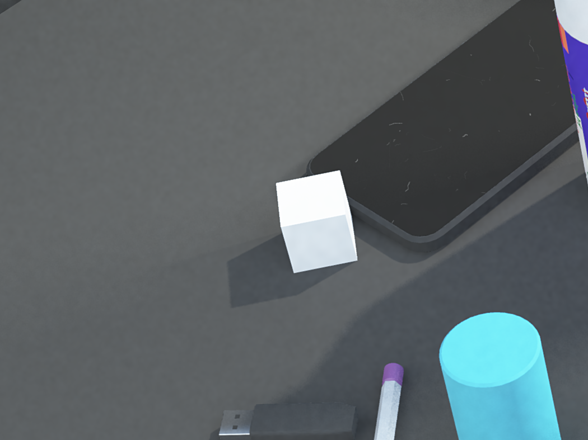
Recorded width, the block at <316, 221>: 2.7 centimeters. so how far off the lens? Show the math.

Physical span = 2.7 cm, as given
Edges: (282, 228), (350, 215)
Span in the image = √((350 - 282)² + (228 - 215)²) = 69 px
Focal length ≈ 3000 px
Distance from the camera = focal length · physical span / span in the image = 3000 · 2.7 / 69 = 117.4 cm
